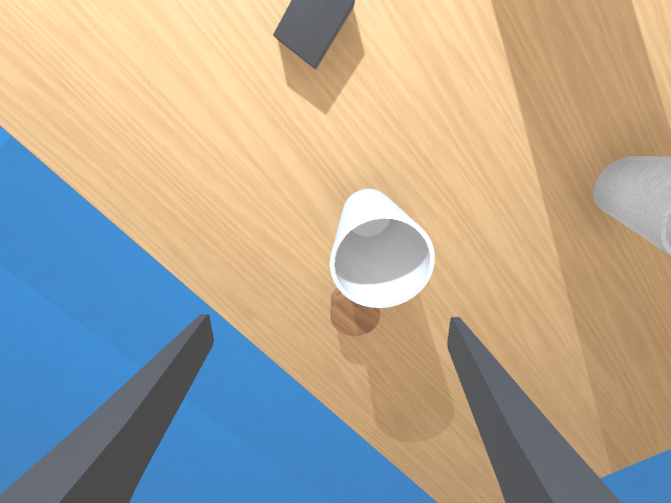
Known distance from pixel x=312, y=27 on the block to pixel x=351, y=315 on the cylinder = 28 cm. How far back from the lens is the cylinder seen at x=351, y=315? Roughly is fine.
38 cm
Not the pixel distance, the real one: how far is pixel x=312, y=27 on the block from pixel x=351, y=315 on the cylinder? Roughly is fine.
28 cm
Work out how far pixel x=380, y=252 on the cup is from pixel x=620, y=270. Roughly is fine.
30 cm
